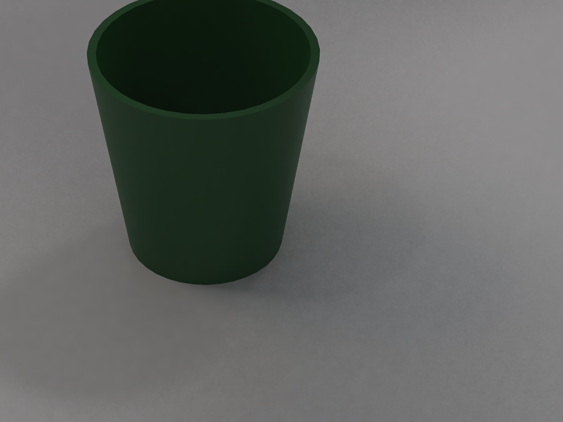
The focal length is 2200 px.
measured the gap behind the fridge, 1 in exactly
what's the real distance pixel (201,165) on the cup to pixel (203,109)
around 2.7 in
